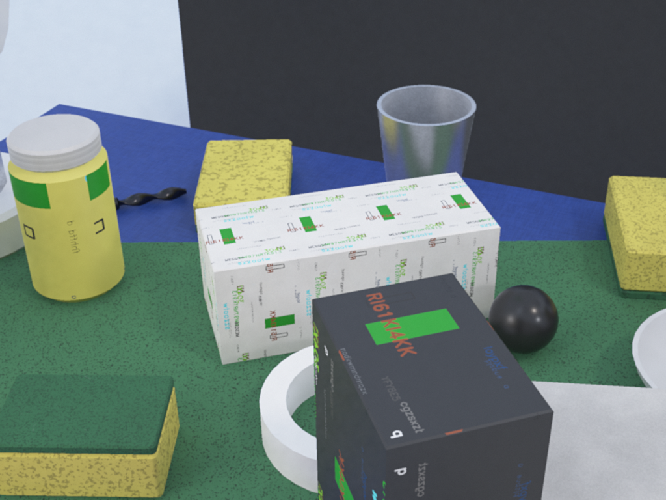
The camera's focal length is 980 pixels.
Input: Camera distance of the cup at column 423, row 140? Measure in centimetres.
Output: About 70.7 centimetres
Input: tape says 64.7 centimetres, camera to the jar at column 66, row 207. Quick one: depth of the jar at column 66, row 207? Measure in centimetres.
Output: 64.7 centimetres
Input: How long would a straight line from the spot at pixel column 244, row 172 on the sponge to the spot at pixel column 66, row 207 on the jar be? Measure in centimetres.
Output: About 19 centimetres
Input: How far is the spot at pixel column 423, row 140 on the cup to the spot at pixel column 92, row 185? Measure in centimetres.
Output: About 24.6 centimetres
